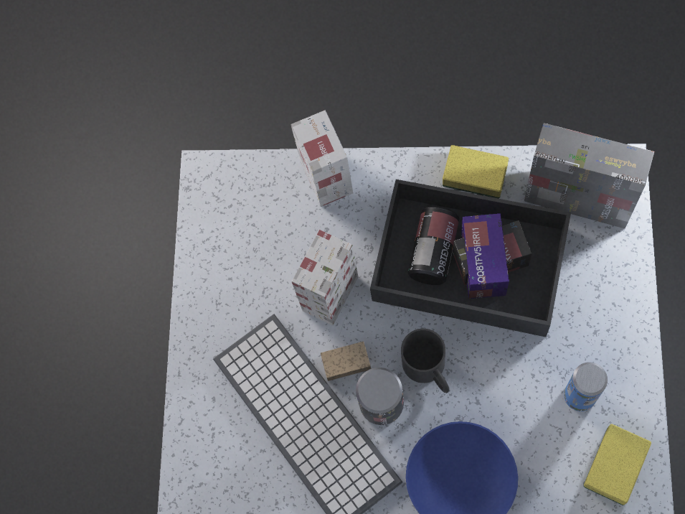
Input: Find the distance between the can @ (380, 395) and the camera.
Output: I'd estimate 6.1 feet.
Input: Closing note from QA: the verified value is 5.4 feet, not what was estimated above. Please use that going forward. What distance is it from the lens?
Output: According to the information above, 5.4 feet.
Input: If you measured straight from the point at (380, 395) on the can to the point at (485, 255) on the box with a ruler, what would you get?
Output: I get 0.9 feet.
